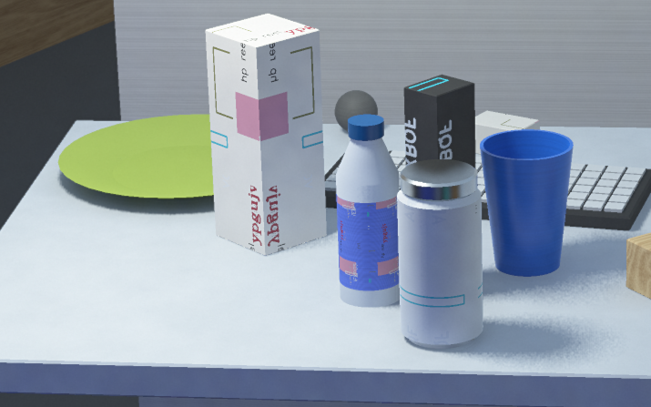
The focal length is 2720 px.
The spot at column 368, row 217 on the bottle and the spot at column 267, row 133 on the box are 0.16 m apart.
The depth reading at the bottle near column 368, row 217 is 2.25 m.
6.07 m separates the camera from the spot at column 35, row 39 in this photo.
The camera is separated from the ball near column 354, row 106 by 2.67 m.
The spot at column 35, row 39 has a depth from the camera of 6.07 m.
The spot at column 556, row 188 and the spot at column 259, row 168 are 0.26 m apart.
